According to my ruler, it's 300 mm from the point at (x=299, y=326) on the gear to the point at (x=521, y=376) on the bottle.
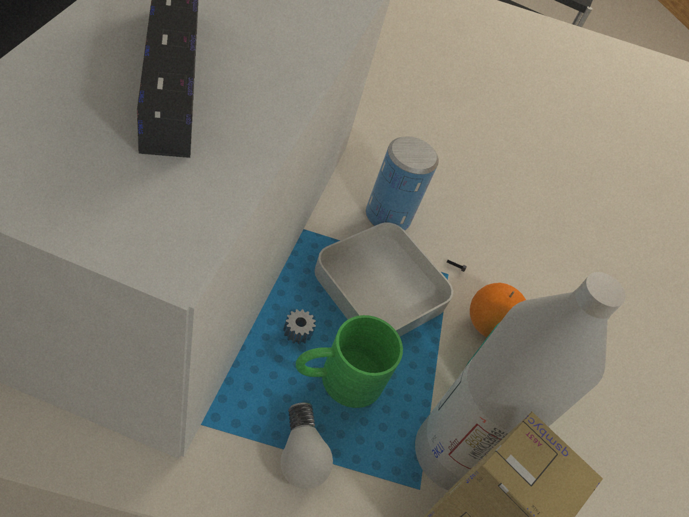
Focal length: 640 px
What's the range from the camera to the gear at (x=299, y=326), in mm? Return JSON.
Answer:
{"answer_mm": 735}
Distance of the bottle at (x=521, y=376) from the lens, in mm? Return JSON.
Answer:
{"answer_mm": 504}
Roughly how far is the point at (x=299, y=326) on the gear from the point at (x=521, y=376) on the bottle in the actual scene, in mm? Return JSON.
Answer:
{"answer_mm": 300}
